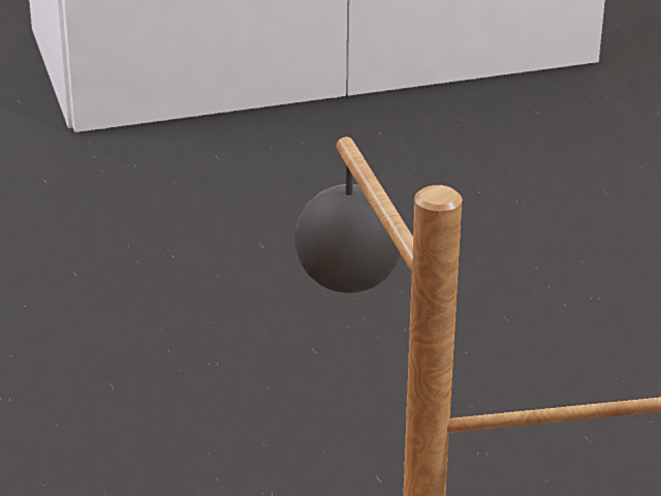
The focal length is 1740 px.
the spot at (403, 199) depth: 57.4 inches
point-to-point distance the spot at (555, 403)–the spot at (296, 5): 19.5 inches
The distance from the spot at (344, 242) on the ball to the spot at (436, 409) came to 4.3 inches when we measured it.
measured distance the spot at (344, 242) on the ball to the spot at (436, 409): 4.3 inches
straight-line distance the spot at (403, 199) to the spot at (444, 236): 28 inches
